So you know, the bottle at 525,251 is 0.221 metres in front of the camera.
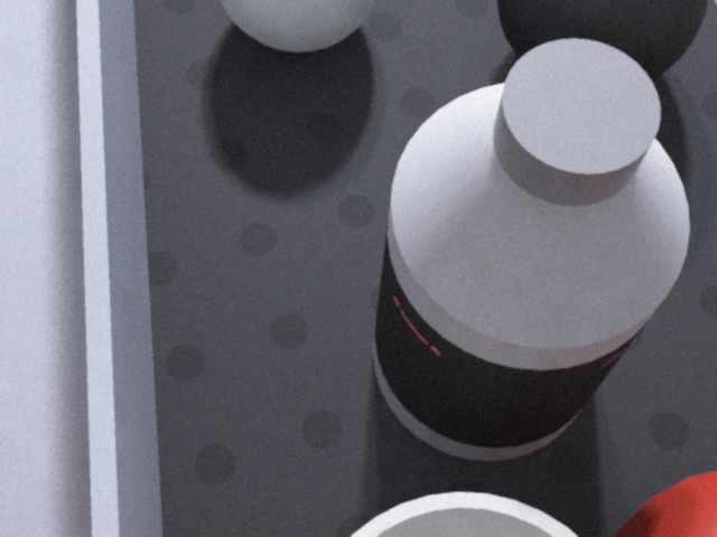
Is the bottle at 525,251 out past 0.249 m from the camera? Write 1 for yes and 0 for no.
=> 0
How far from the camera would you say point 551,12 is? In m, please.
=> 0.327 m
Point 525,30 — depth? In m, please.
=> 0.337 m
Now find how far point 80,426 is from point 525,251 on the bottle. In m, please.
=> 0.159 m
